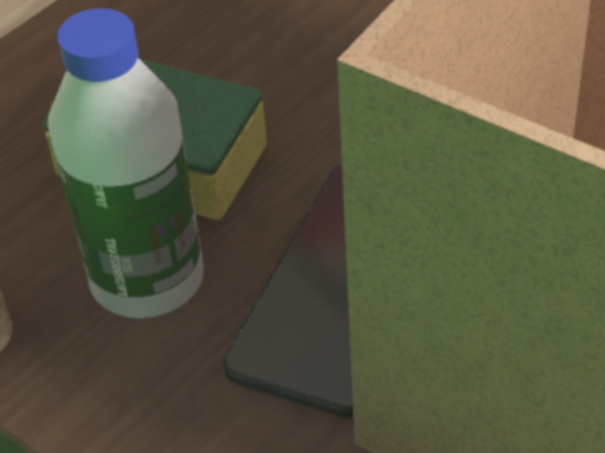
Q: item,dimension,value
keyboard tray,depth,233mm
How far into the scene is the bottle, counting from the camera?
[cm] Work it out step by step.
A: True size: about 5.3 cm
Opposite edges: (61, 178), (183, 147)
Size in pixels = sqrt((183 - 61)^2 + (178 - 147)^2) = 126 px
Focal length: about 1430 px
Distance = focal length * true size / size in pixels = 1430 * 5.3 / 126 = 60.2 cm
